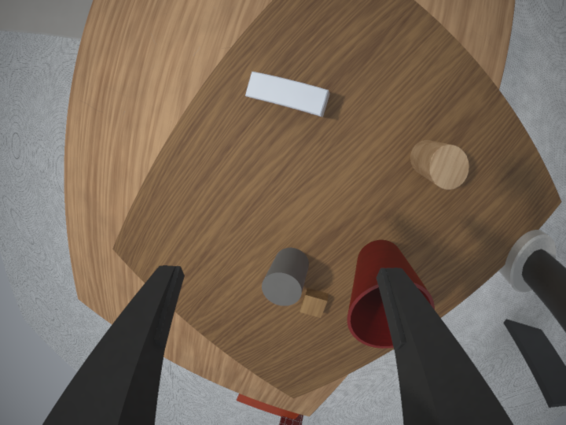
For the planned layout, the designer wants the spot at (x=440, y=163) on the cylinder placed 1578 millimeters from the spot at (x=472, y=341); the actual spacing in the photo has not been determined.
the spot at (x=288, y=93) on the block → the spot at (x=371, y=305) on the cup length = 238 millimeters
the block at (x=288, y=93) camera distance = 240 millimeters
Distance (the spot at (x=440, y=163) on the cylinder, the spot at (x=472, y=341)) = 1794 millimeters
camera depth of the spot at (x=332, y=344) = 365 millimeters
